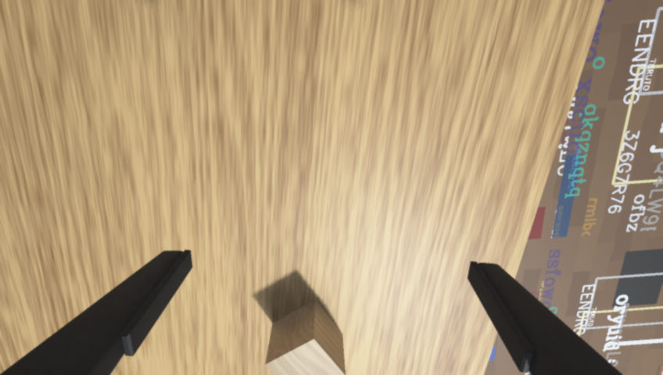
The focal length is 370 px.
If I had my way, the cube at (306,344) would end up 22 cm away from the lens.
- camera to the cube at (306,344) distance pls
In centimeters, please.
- About 21 cm.
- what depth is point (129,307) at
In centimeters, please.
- About 8 cm.
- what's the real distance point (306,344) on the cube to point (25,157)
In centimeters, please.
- About 19 cm.
